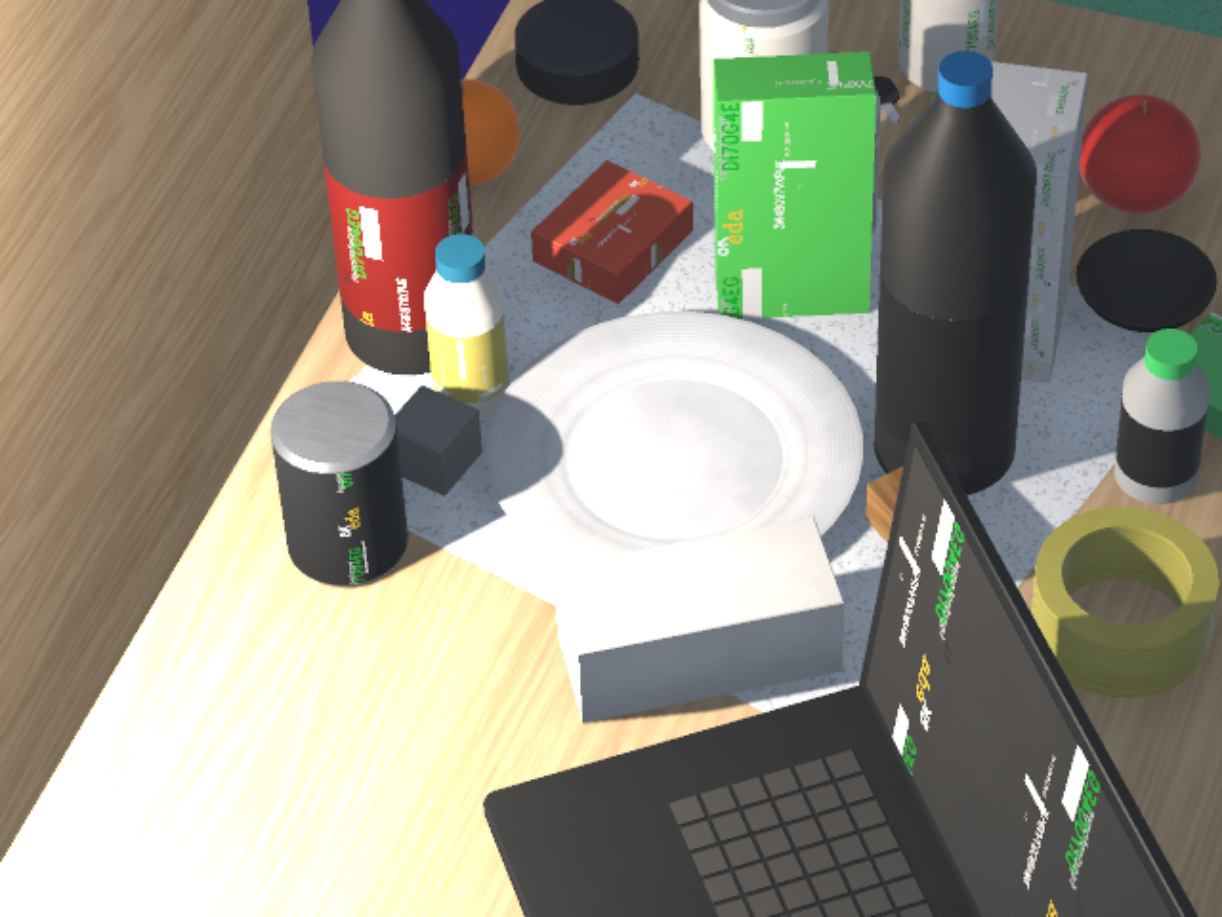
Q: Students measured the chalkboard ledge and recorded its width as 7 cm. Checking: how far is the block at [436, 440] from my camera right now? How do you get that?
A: True size ≈ 5.8 cm
Edges: (395, 423), (476, 459)
Apparent size = √((476 − 395)² + (459 − 423)²) = 89 px
Focal length ≈ 3590 px
Depth = focal length × true size ÷ apparent size = 3590 × 5.8 ÷ 89 = 234.0 cm
